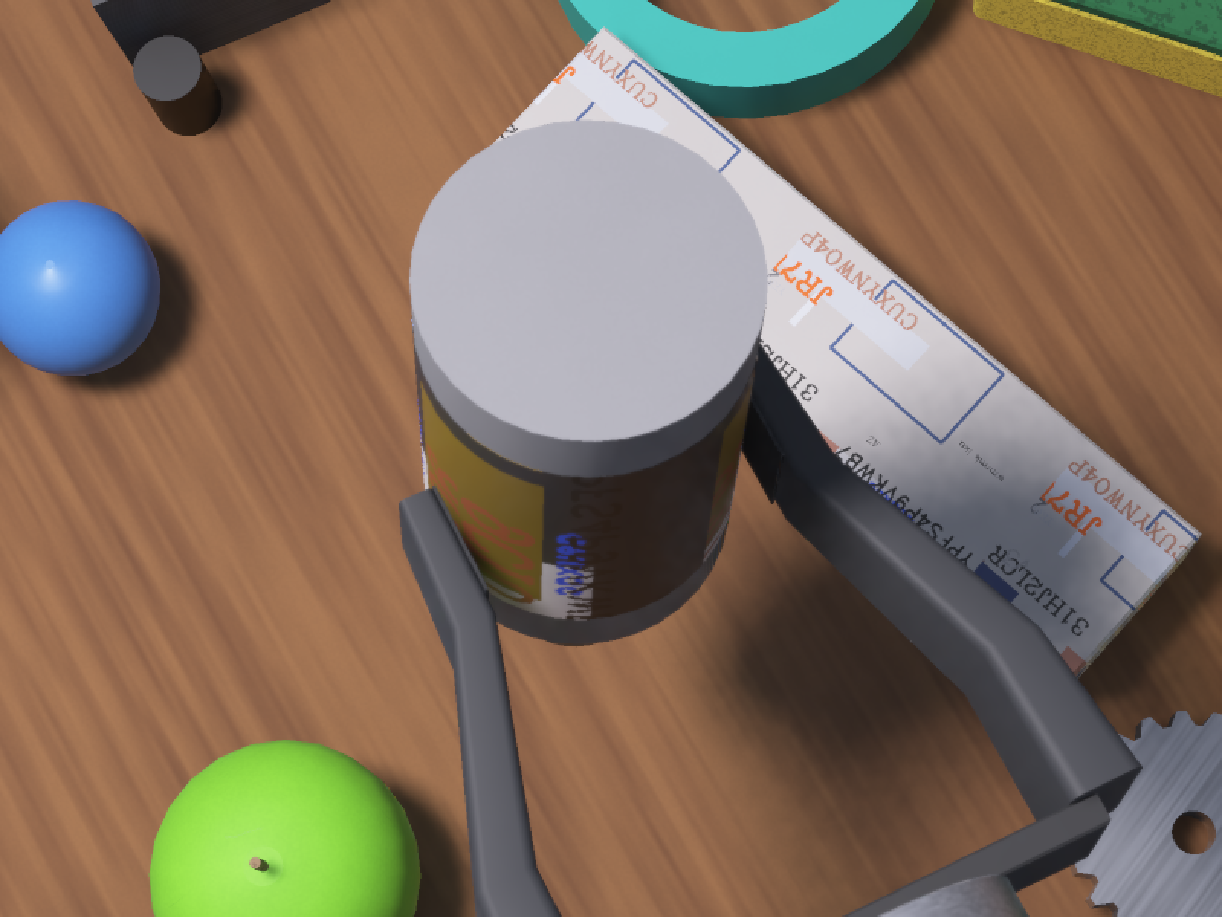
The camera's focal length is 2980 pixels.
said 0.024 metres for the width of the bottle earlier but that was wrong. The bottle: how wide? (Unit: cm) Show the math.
Depth ≈ 50.2 cm
Edges: (418, 392), (753, 372)
Span in pixels = √((753 - 418)² + (392 - 372)²) = 336 px
Real span = depth · span in pixels / focal length = 50.2 · 336 / 2980 = 5.7 cm
